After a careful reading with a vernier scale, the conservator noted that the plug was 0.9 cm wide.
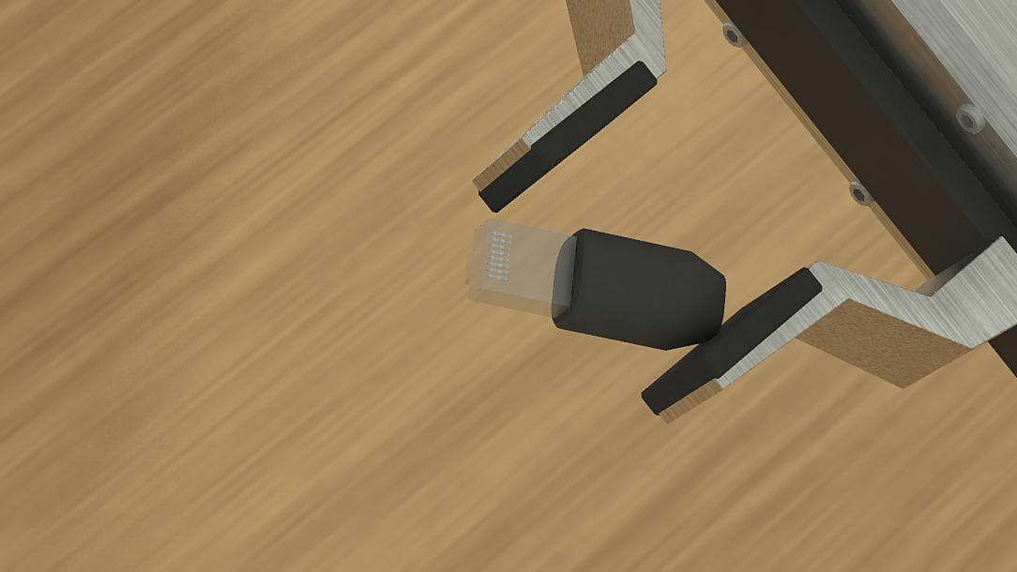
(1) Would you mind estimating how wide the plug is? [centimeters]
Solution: 0.9 cm.
